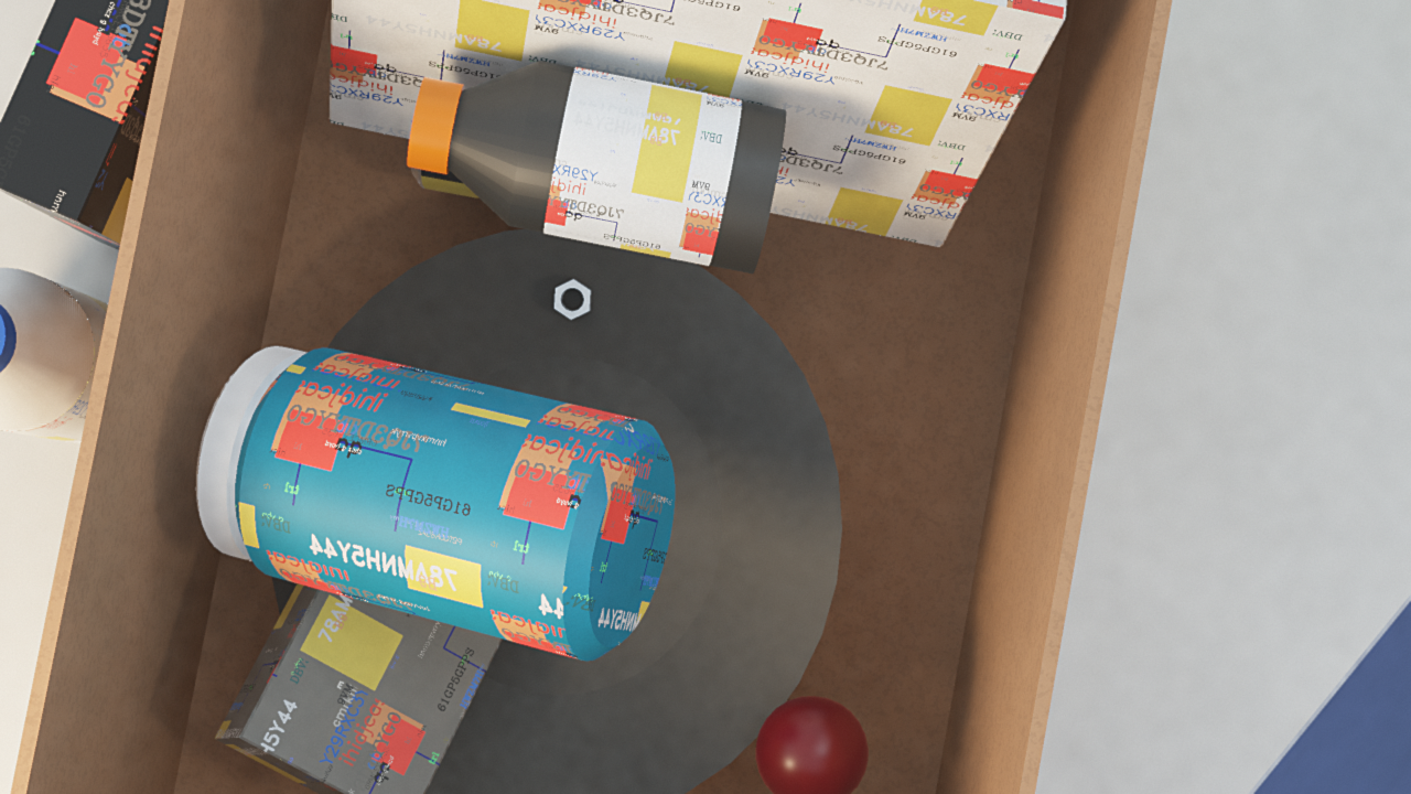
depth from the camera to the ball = 32.2 inches
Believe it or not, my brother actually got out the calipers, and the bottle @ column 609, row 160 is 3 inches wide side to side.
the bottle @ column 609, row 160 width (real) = 3 inches
